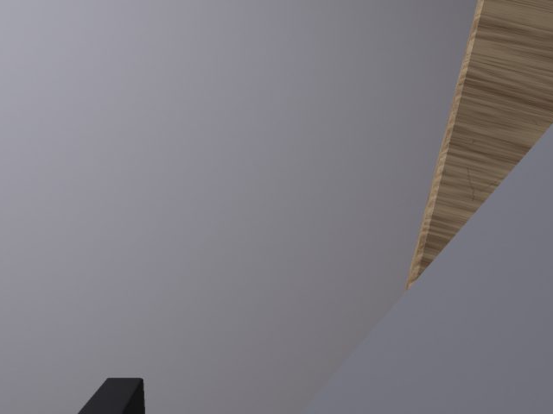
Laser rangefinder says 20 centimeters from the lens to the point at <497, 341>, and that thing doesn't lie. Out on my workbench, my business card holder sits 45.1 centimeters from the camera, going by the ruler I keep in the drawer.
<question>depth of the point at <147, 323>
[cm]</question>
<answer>107.3</answer>
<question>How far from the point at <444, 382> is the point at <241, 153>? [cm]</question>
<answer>117.5</answer>
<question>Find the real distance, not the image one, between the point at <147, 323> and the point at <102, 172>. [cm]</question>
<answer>39</answer>
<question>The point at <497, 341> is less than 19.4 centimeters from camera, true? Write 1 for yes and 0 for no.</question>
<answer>0</answer>
